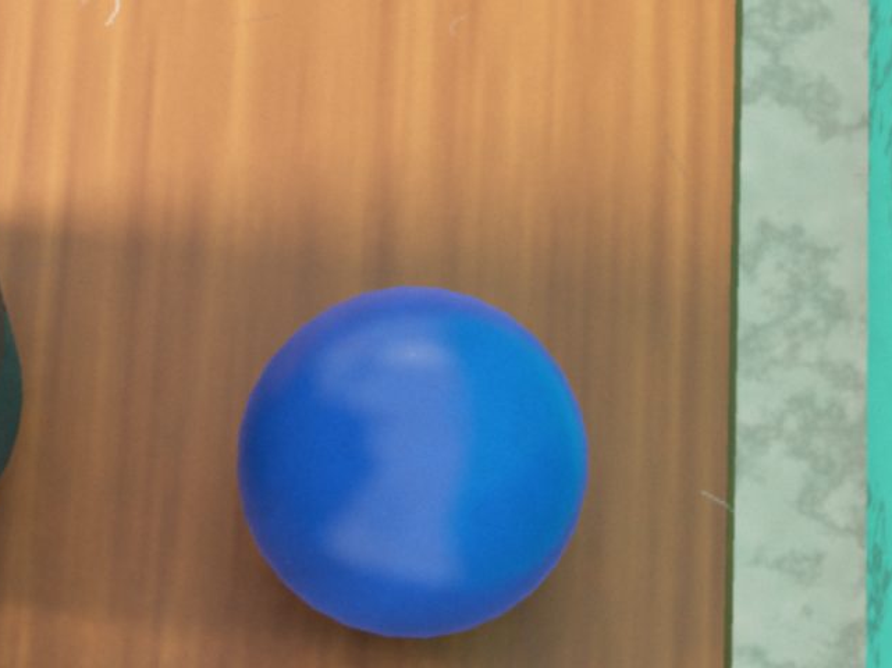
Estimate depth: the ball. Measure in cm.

Its depth is about 58.2 centimeters.

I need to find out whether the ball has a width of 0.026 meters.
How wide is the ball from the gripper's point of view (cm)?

roughly 6.5 centimeters

